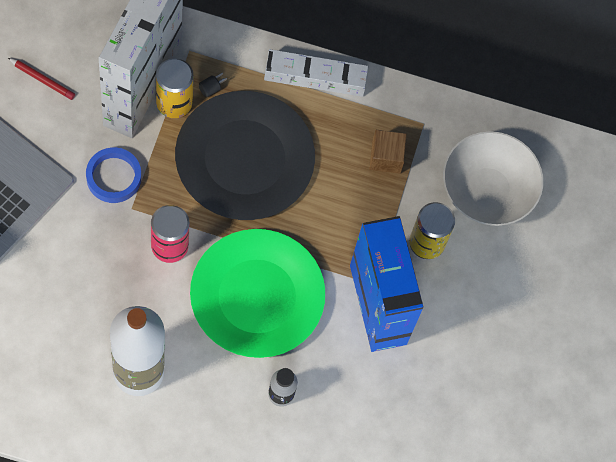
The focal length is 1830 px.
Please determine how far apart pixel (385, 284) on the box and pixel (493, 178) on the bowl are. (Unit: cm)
42 centimeters
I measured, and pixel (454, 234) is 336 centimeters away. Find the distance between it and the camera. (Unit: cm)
336 centimeters
